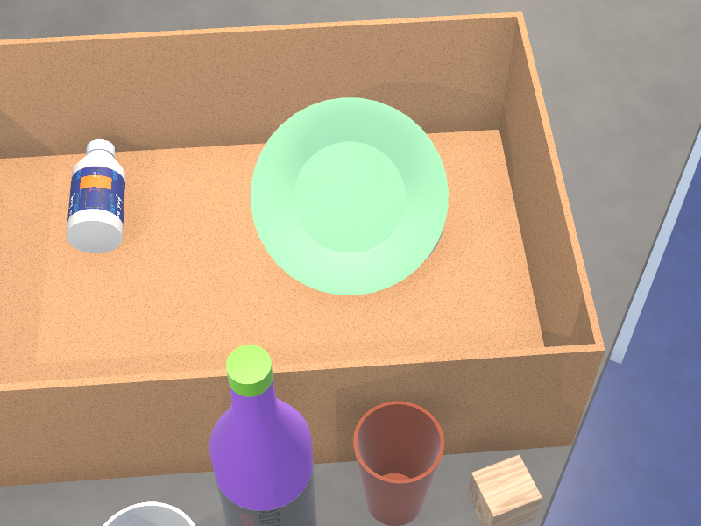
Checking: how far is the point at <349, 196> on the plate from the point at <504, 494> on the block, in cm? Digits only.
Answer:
34.1
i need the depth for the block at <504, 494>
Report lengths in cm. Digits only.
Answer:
95.6
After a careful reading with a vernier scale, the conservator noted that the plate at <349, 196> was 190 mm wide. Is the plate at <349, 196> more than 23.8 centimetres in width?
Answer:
No
